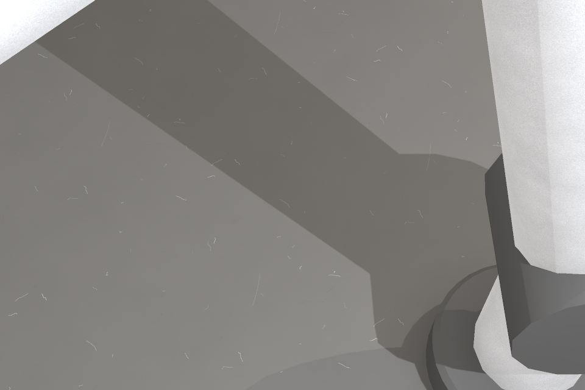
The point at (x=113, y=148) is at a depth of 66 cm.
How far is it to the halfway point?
33 cm
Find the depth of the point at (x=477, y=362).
56.5 cm
